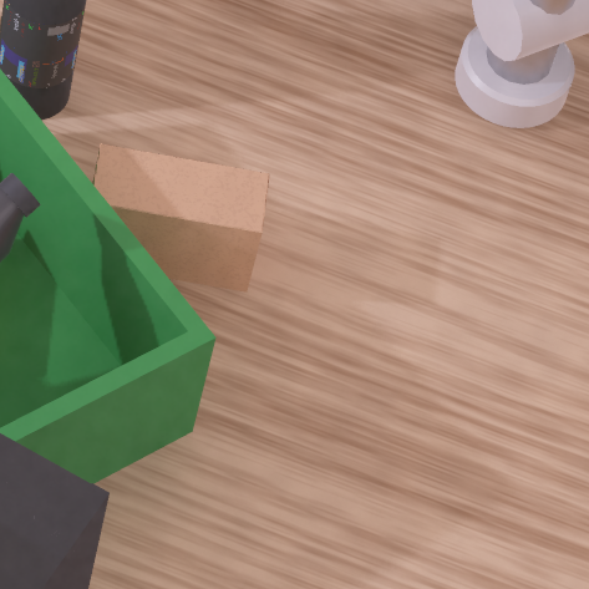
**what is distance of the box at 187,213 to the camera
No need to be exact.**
approximately 259 cm

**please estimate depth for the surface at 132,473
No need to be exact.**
approximately 255 cm

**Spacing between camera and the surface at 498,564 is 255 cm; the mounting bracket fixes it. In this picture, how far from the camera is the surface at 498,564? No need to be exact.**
255 cm

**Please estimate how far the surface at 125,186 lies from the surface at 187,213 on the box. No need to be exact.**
approximately 5 cm

